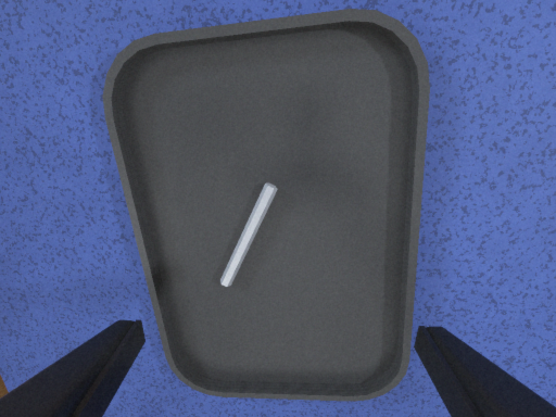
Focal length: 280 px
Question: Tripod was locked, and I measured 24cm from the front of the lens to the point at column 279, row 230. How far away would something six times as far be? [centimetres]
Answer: 144cm

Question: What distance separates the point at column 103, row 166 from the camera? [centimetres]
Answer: 24.2cm

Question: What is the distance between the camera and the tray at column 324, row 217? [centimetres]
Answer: 23.3cm

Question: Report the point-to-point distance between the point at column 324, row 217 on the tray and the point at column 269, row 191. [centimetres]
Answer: 5cm

